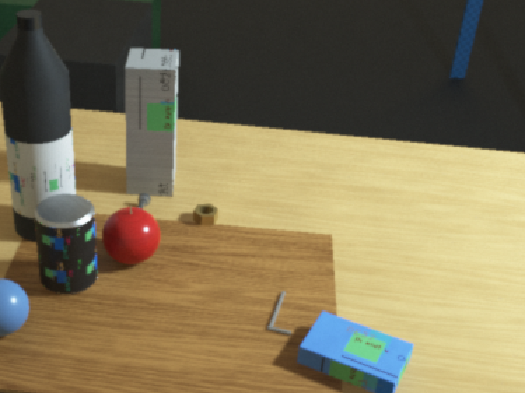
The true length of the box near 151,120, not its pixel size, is 21.5 centimetres.
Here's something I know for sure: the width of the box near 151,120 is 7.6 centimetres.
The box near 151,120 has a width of 7.6 centimetres.
